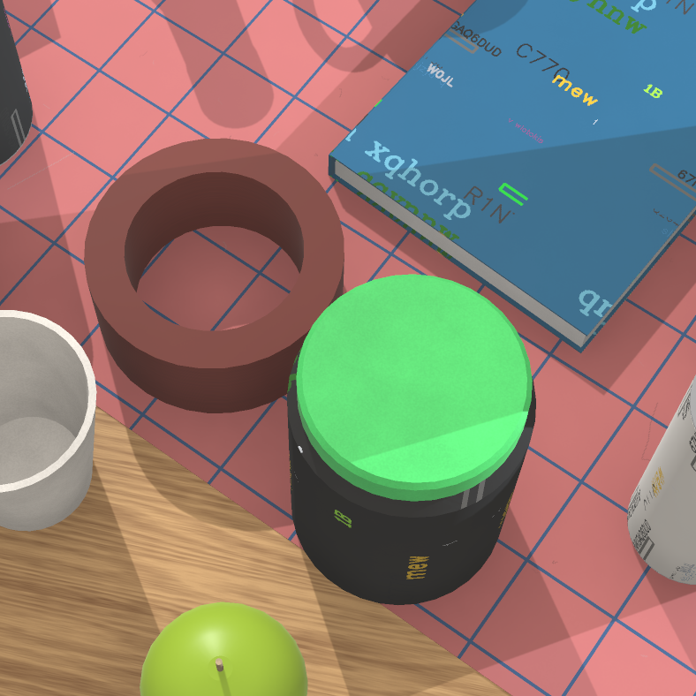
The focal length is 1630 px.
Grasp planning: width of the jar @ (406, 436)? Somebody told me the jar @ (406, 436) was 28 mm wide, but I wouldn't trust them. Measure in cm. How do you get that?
Depth ≈ 57.6 cm
Edge pixels: (289, 439), (530, 439)
Apparent size = 530 - 289 = 241 px
Physical size = depth * apparent size / focal length = 57.6 * 241 / 1630 = 8.5 cm
